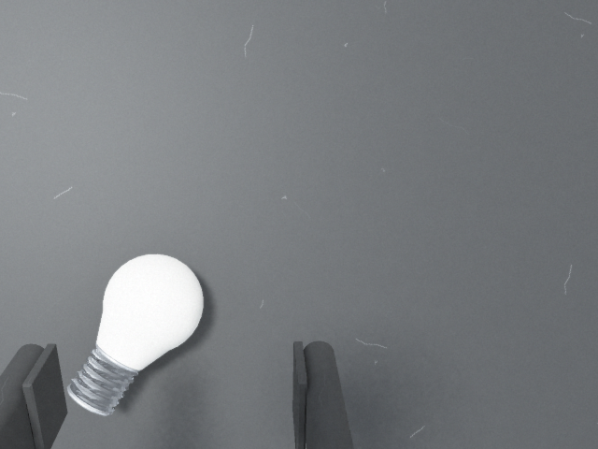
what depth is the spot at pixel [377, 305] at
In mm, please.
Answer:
323 mm
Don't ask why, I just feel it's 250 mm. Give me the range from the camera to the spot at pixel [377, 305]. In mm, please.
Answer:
323 mm
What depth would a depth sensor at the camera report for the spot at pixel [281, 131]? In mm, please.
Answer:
314 mm
